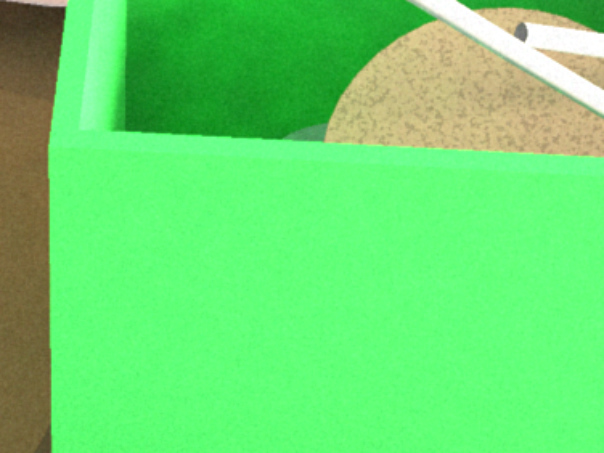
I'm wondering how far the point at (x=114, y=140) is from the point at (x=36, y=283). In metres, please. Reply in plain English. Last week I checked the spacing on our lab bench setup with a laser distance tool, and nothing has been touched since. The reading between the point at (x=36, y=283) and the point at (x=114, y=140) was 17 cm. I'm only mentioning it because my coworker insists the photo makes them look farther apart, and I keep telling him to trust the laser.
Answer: Straight-line distance, the point at (x=36, y=283) to the point at (x=114, y=140): 0.17 metres.
